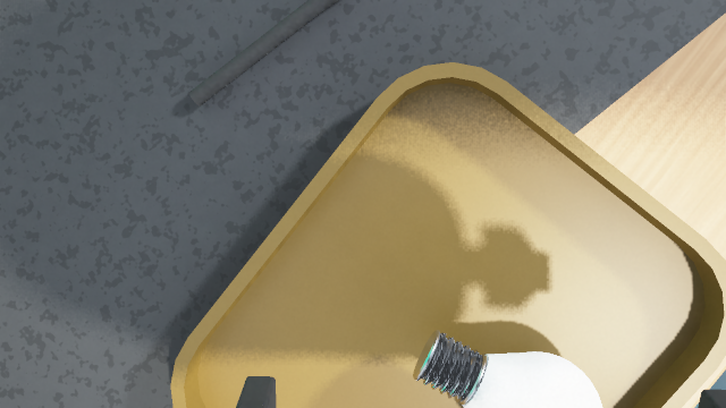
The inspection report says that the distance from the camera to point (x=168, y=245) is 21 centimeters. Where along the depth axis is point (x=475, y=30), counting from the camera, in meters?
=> 0.197
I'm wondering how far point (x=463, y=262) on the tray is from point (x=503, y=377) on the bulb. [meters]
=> 0.04
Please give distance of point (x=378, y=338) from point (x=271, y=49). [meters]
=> 0.101
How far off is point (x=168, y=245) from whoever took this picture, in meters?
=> 0.21
